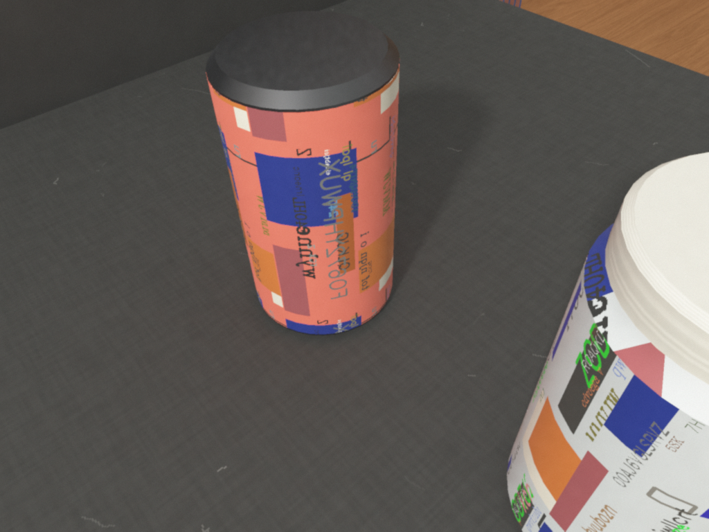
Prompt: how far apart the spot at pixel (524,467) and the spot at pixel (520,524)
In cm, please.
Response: ~2.7 centimetres

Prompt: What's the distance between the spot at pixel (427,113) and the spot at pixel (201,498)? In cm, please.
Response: ~27.9 centimetres

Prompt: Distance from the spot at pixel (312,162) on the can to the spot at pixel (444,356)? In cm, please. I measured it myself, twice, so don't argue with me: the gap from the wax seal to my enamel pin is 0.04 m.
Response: ~11.1 centimetres

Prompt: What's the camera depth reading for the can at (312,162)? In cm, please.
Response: ~18.4 centimetres

